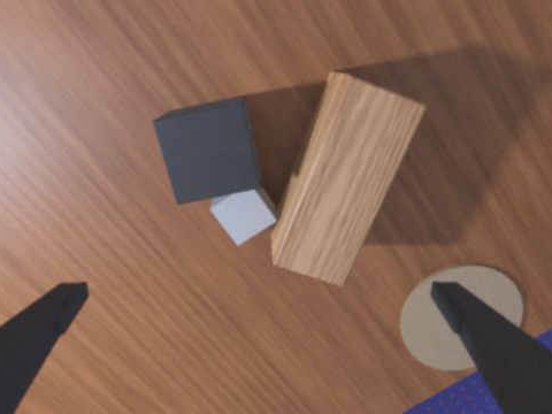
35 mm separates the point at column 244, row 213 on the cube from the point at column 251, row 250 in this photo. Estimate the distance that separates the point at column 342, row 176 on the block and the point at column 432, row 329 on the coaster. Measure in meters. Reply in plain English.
0.123m
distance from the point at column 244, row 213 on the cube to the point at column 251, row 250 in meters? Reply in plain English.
The stated value is 0.035m.
